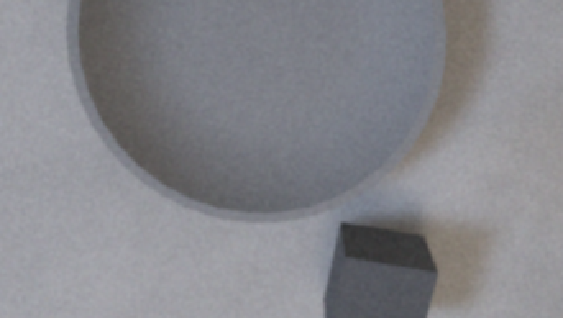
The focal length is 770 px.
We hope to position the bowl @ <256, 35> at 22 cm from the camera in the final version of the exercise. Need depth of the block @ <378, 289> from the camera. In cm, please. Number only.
21.8
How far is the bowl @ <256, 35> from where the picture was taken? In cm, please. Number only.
22.1
